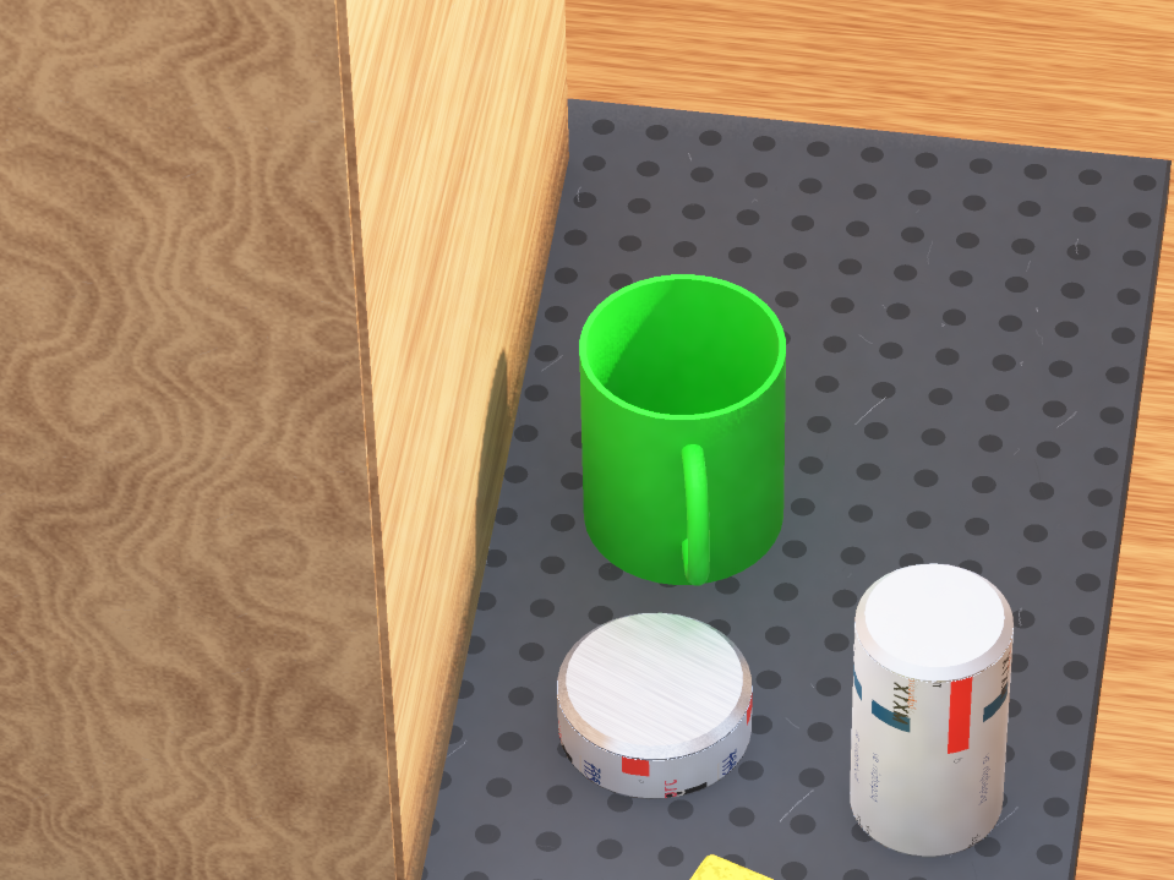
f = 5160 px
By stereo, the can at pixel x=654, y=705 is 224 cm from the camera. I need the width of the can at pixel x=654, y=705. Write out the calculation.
Depth ≈ 224.0 cm (your figure)
Endpoints: (557, 706), (751, 706)
Size in pixels = 751 - 557 = 194 px
Actual size = depth × size in pixels / focal length = 224.0 × 194 / 5160 = 8.4 cm
